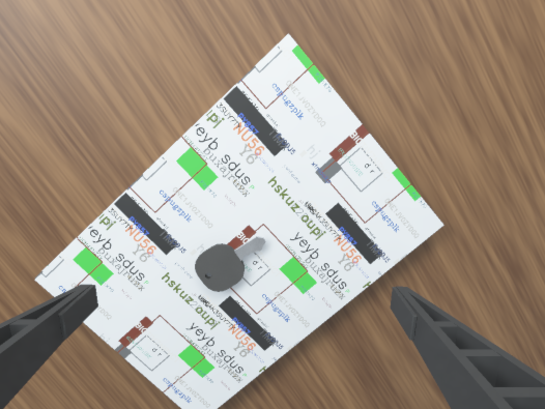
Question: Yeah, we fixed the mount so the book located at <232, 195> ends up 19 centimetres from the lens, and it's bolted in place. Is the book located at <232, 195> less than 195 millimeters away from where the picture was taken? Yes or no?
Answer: yes

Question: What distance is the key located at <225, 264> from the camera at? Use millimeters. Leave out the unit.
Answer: 194

